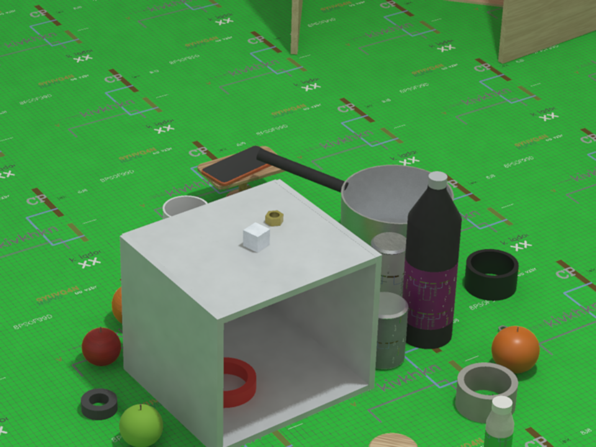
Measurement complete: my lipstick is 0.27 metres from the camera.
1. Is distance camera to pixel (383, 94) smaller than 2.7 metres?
Nope
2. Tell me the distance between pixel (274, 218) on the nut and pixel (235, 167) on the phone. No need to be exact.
That's roughly 0.5 metres.
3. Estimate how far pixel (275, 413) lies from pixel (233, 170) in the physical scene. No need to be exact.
That's roughly 0.6 metres.
